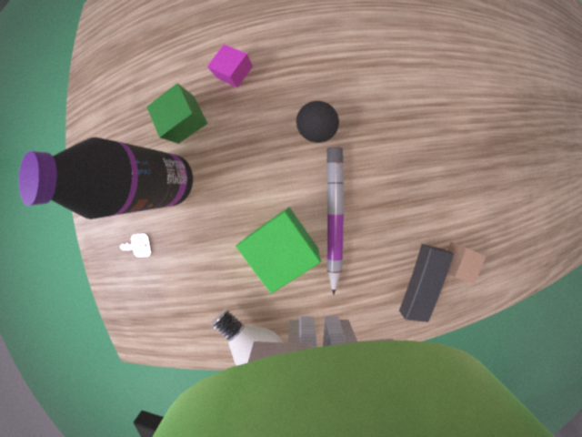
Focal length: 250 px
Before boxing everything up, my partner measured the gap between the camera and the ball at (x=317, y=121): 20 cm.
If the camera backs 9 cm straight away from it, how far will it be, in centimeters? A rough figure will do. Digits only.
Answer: 29
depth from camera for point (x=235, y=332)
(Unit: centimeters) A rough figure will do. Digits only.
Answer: 23
